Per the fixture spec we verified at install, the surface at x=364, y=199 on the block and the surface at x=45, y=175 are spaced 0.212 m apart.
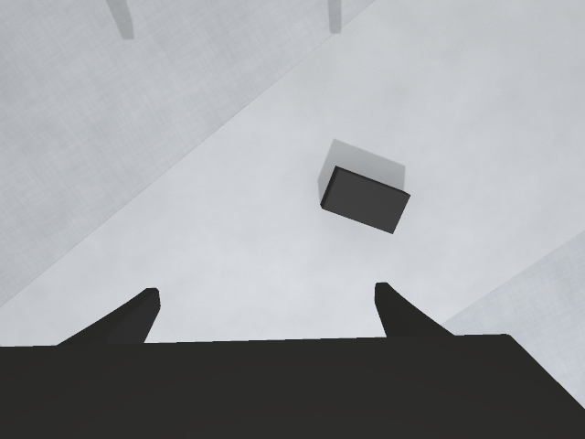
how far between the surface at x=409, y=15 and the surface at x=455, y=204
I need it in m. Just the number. 0.126
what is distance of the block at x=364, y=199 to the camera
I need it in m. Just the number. 0.241
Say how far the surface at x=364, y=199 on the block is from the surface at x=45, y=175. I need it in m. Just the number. 0.212
